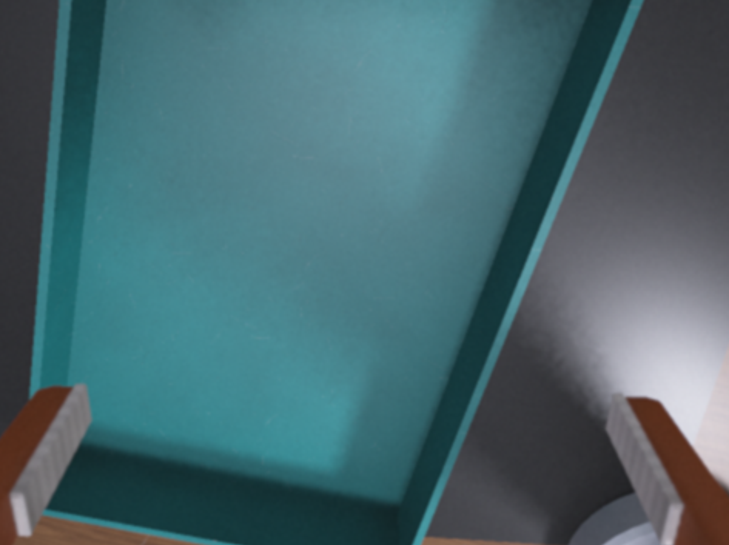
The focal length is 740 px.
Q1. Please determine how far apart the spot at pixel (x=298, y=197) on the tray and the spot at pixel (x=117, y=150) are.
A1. 6.5 cm

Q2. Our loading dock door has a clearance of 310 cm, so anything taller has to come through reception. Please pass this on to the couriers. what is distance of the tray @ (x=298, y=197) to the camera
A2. 26.6 cm

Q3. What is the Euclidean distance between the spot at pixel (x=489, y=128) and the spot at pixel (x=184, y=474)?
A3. 19.8 cm

